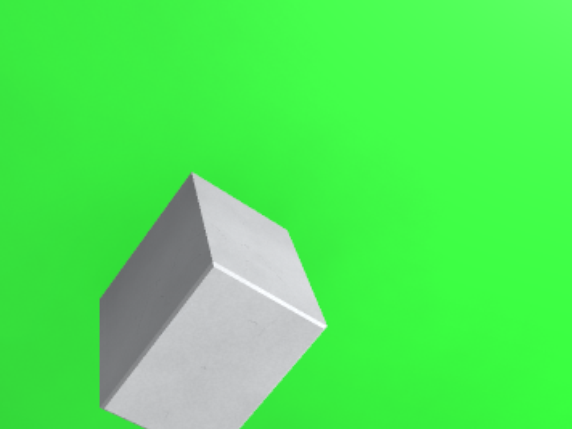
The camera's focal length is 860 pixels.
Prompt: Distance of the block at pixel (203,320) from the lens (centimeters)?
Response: 23

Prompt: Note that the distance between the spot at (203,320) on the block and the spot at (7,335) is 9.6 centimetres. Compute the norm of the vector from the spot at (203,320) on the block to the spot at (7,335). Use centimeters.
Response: 9.6

